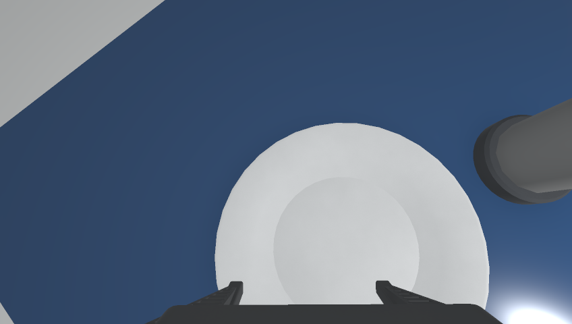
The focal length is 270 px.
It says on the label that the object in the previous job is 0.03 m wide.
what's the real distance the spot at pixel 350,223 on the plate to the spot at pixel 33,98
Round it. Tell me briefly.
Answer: Around 1.34 m, point to point.
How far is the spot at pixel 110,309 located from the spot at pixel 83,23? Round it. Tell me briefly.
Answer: It's about 1.31 m.
